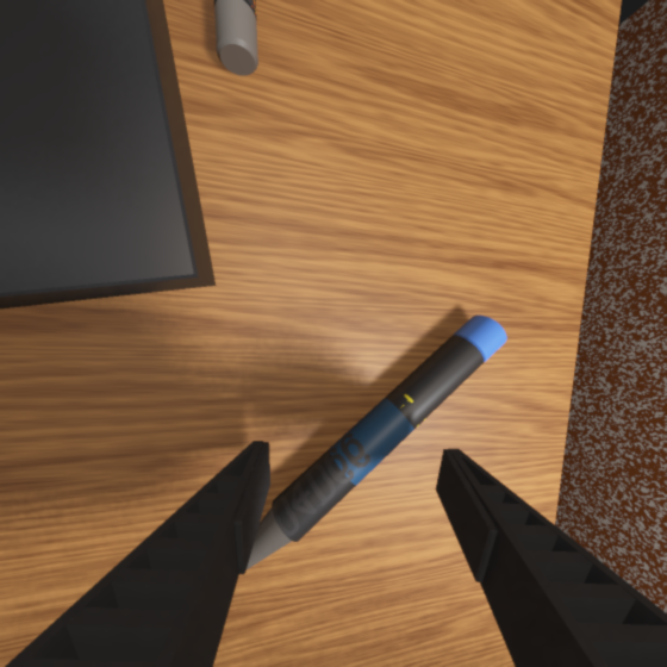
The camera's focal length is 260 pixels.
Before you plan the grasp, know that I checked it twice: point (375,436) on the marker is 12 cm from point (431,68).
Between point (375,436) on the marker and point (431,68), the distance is 12 cm.
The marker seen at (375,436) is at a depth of 8 cm.
